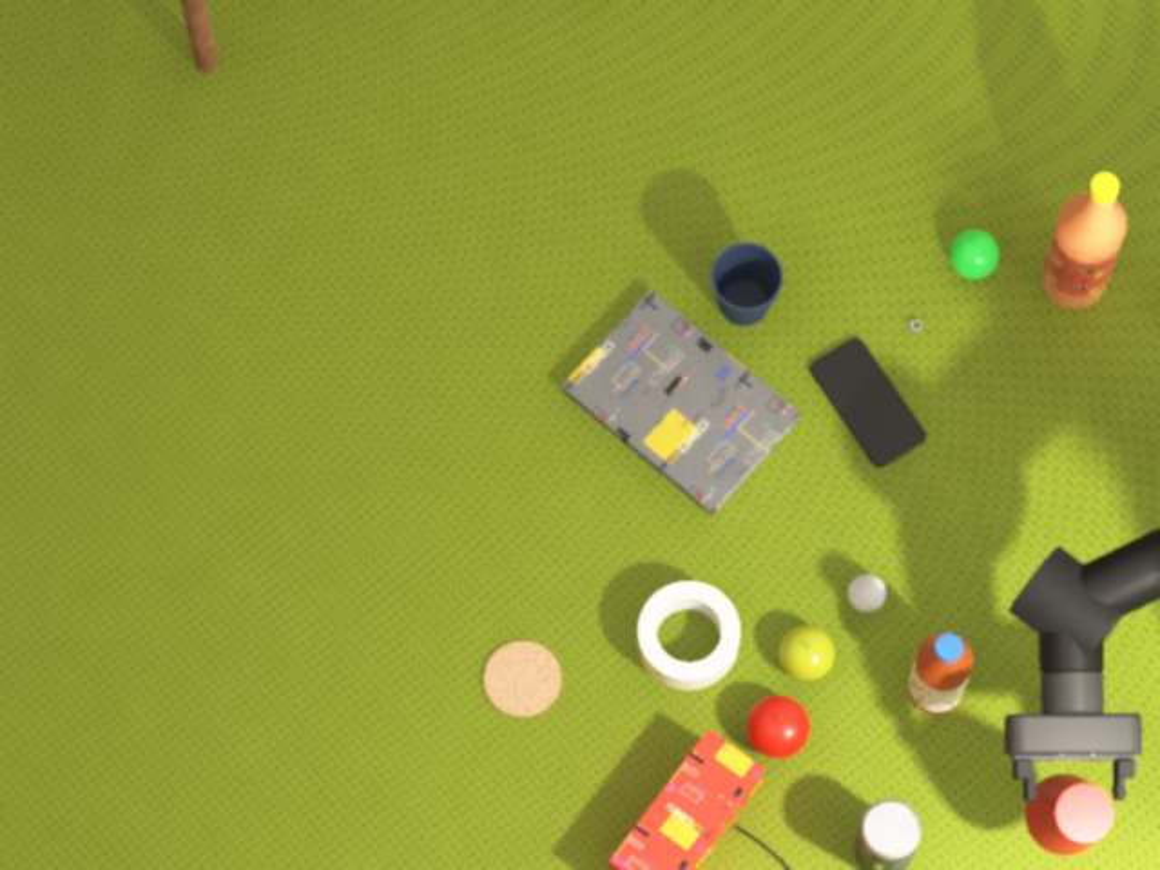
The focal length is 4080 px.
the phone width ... 0.07 m.
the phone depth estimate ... 4.74 m.
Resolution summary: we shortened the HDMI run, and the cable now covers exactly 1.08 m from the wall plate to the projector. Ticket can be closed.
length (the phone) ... 0.15 m.
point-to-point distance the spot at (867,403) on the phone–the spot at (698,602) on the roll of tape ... 0.32 m.
